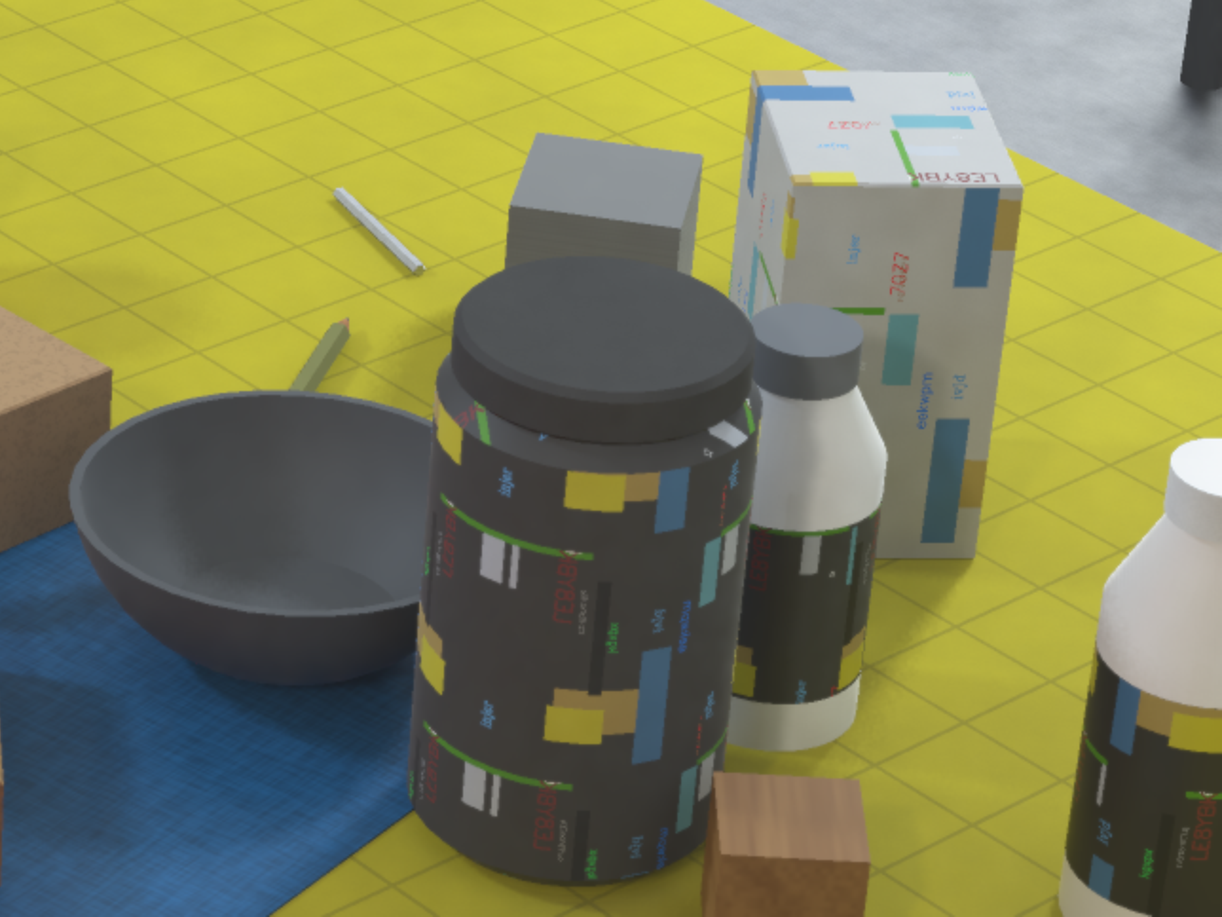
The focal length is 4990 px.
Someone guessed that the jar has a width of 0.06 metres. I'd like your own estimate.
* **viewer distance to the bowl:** 1.42 metres
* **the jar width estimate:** 0.08 metres
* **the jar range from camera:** 1.23 metres
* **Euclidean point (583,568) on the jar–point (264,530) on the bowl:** 0.2 metres
